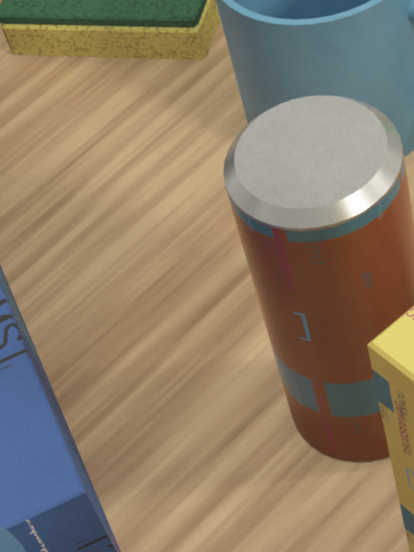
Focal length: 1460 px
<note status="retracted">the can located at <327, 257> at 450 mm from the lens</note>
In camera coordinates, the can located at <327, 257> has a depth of 422 mm.
